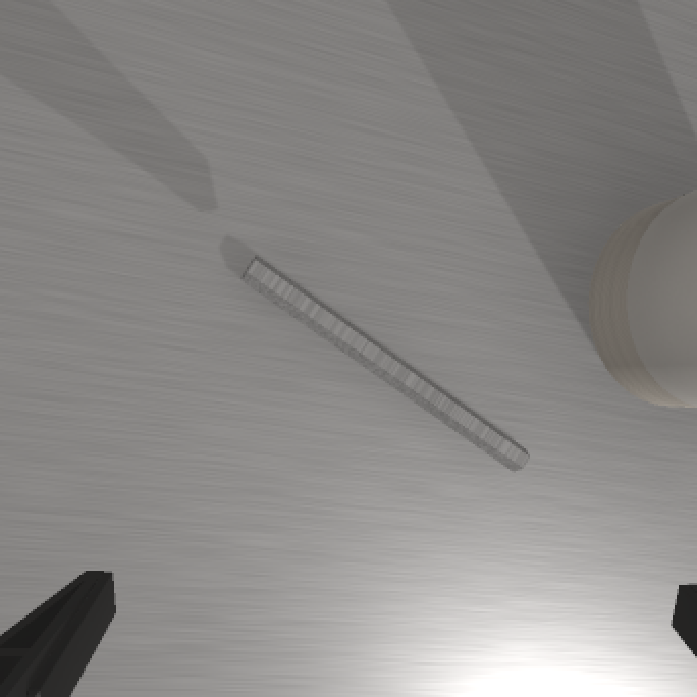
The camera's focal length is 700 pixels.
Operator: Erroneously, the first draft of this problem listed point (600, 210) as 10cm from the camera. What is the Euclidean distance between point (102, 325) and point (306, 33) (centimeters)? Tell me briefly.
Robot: Around 8cm.
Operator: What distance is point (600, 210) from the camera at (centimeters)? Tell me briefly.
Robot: Somewhere near 18.8cm.
